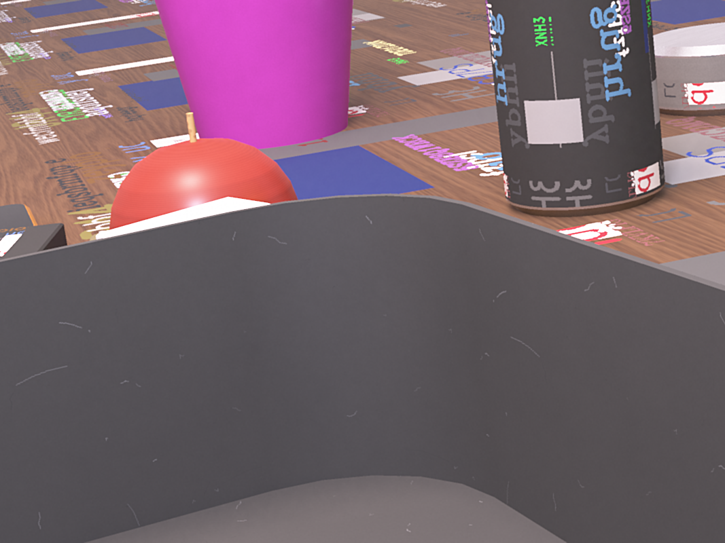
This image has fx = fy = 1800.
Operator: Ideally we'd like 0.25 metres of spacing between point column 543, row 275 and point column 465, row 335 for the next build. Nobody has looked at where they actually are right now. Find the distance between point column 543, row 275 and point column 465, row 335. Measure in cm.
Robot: 4.7 centimetres
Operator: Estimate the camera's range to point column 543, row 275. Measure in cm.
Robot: 39.3 centimetres
